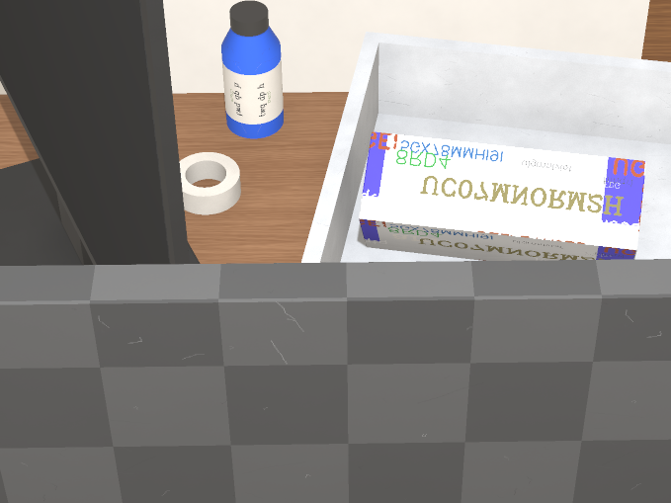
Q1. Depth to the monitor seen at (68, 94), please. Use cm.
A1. Roughly 100.3 cm

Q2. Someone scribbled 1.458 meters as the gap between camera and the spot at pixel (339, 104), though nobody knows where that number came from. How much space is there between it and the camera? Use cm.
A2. Roughly 137 cm

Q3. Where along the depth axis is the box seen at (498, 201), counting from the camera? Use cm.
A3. Roughly 116.8 cm

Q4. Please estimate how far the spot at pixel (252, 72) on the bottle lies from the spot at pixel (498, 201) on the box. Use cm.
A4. Roughly 24.3 cm

